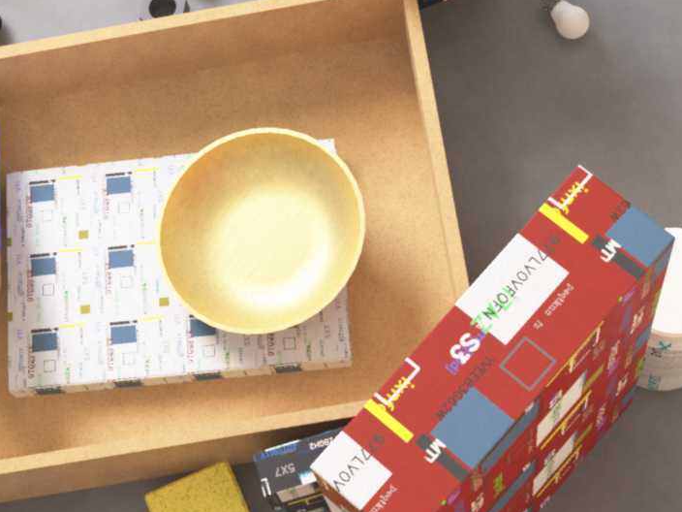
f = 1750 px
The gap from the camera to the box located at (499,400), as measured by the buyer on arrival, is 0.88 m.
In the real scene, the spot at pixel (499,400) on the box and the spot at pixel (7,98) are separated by 0.59 m, point to point.
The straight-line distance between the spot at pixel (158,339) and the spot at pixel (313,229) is 0.13 m.
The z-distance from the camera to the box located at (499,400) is 0.88 m.
